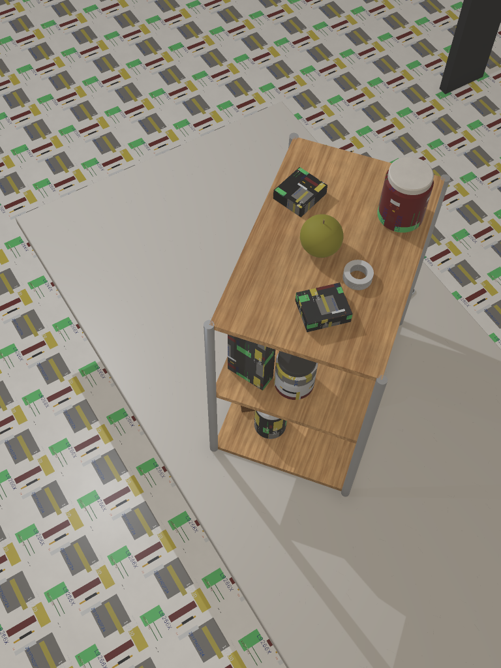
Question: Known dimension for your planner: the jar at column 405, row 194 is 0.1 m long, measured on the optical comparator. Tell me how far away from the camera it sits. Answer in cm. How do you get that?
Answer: Real size = 10.0 cm (as stated)
Edges: (394, 231), (416, 158)
Size in the image = √((416 − 394)² + (231 − 158)²) = 76 px
Focal length ≈ 850 px
Depth = focal length × real size ÷ size in the image = 850 × 10.0 ÷ 76 = 111.8 cm
